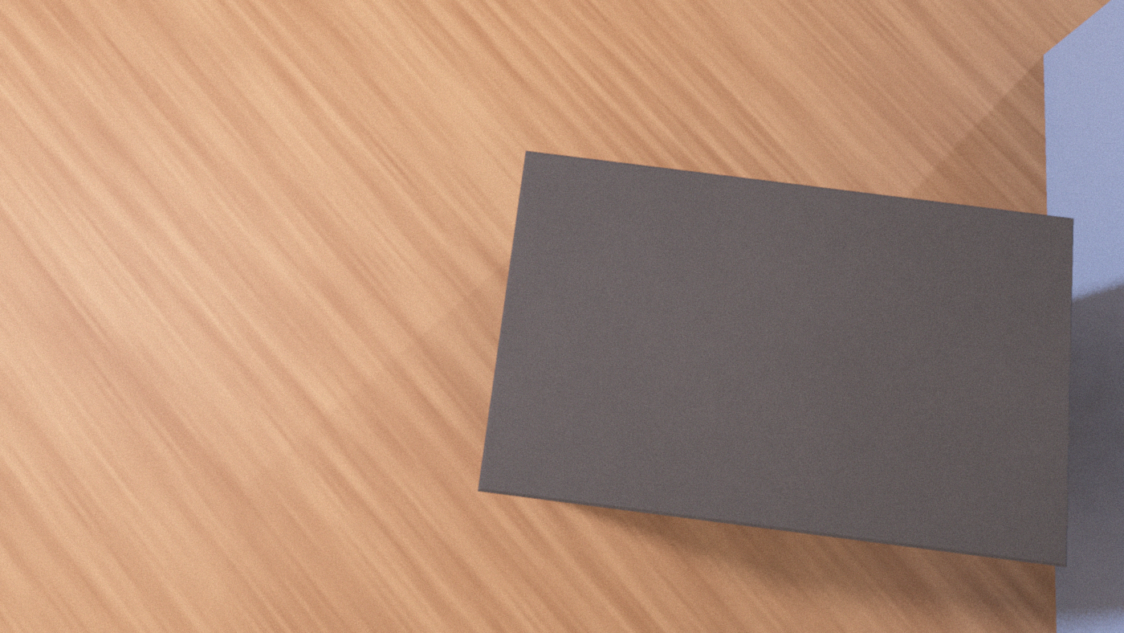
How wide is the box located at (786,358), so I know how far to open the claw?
around 8.3 cm

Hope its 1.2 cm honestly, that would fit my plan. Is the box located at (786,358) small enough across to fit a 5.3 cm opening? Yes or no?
no

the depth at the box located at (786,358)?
around 19 cm

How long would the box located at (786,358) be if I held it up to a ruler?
around 13.6 cm

